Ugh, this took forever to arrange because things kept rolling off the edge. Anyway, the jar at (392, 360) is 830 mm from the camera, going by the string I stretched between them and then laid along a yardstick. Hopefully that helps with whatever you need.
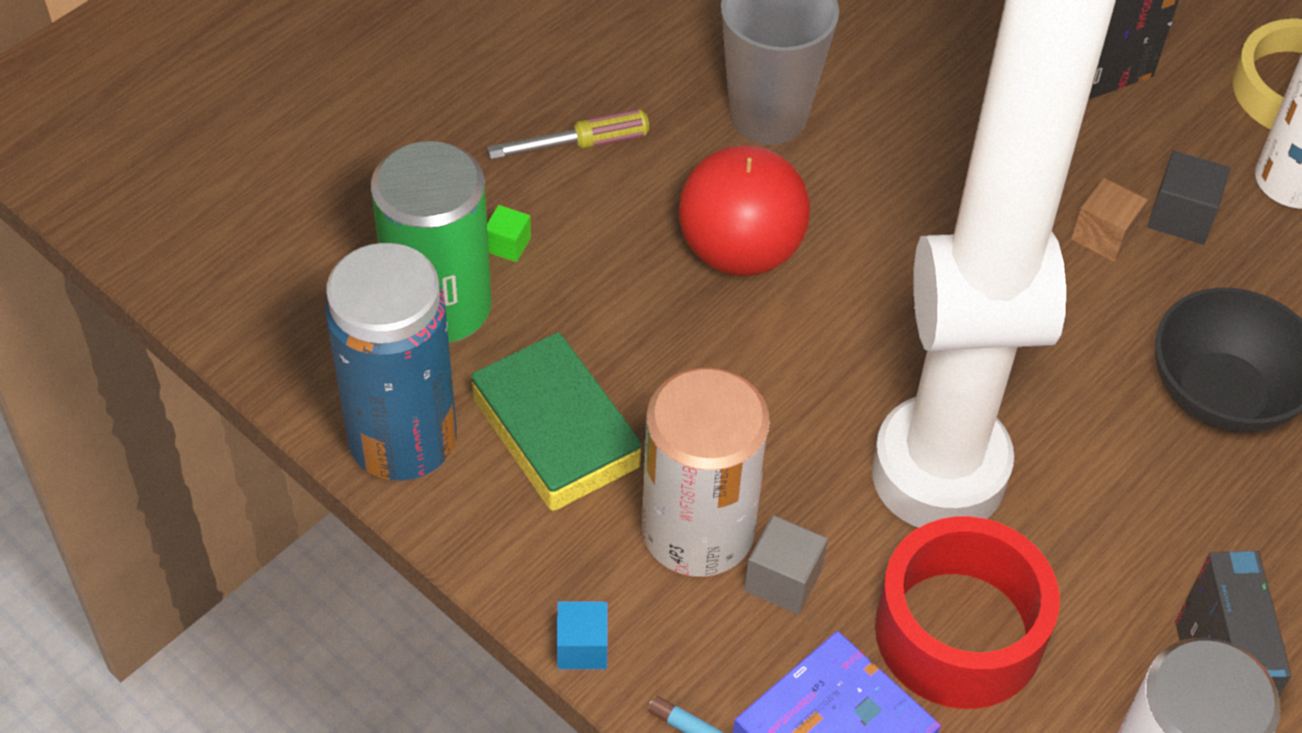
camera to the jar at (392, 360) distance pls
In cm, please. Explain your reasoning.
Depth ≈ 83.0 cm (your figure)
So the depth is 83.0 cm.
